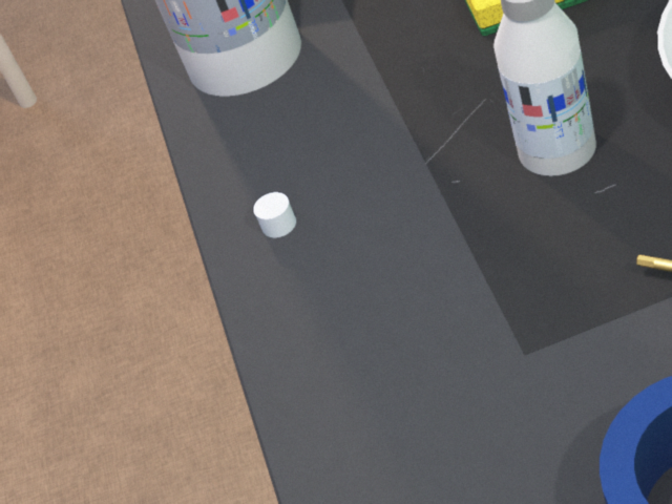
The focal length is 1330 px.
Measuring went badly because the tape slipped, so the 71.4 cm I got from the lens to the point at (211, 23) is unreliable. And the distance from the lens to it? 91.5 cm
